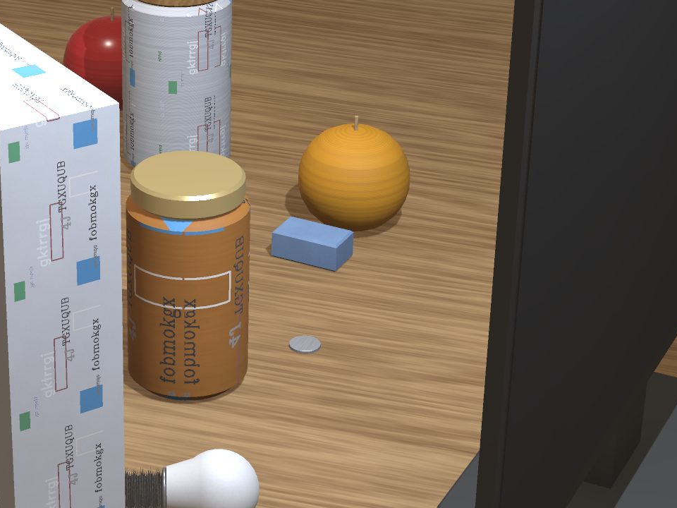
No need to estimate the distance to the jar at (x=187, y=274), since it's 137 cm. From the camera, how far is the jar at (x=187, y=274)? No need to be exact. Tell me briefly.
137 cm from the camera.
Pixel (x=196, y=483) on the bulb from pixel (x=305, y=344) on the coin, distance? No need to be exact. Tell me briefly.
Straight line: 25 cm.
